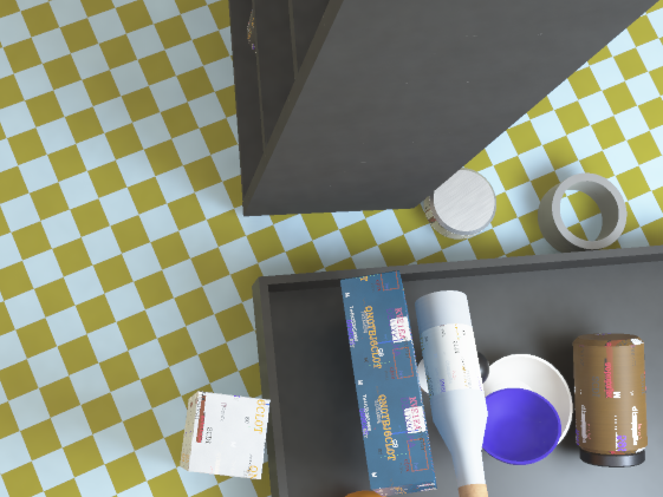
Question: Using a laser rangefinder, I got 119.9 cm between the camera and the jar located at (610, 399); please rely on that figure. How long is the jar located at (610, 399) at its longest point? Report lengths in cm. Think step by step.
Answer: Depth = 119.9 cm, as given
Edges: (608, 333), (612, 466)
Size in the image = sqrt((612 - 608)^2 + (466 - 333)^2) = 133 px
Focal length ≈ 1050 px
Actual size = depth * size in the image / focal length = 119.9 * 133 / 1050 = 15.2 cm
